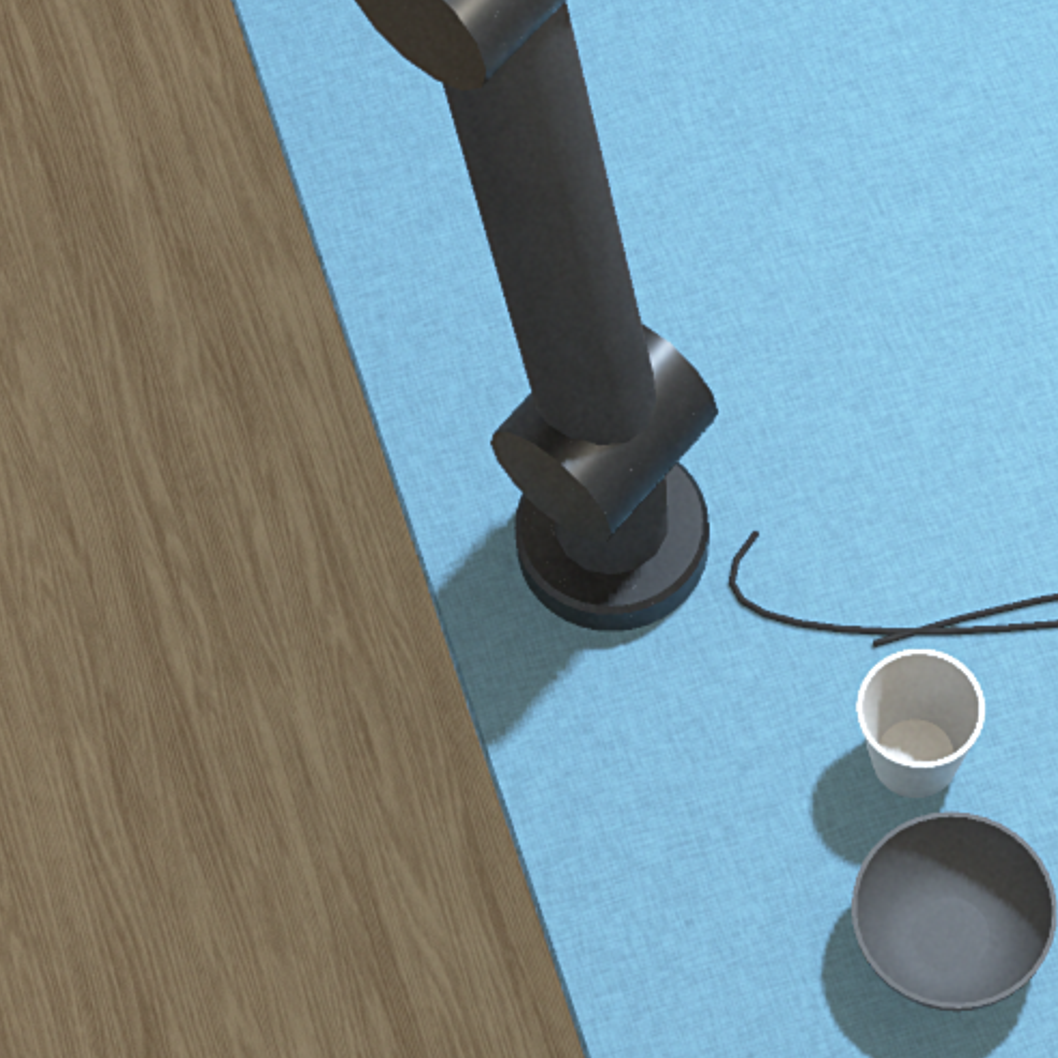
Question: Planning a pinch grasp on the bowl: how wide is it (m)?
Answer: Maybe 0.12 m.

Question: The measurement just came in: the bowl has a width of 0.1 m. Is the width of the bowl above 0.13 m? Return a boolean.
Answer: false

